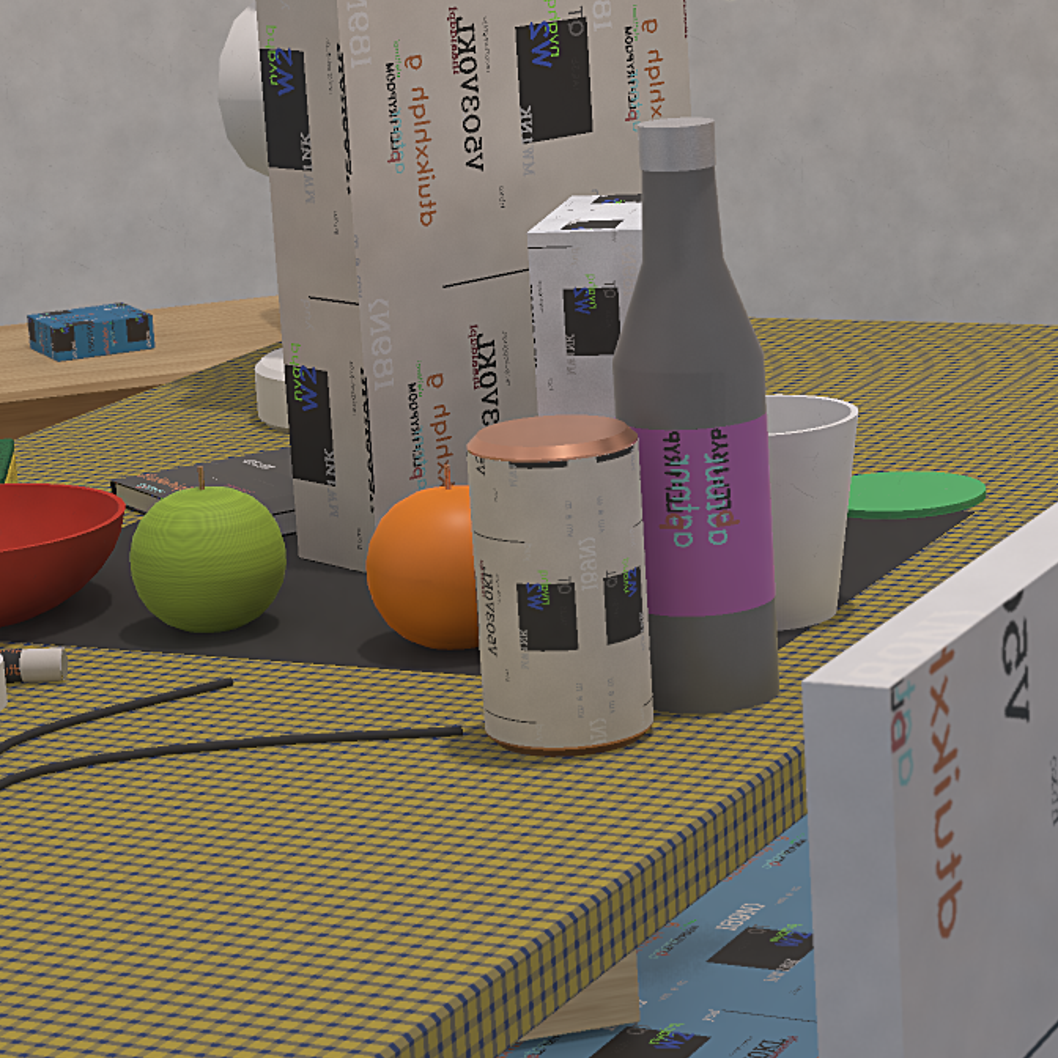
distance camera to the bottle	1.4 metres
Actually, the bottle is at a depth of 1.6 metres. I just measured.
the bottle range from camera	1.6 metres
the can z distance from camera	1.56 metres
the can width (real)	0.07 metres
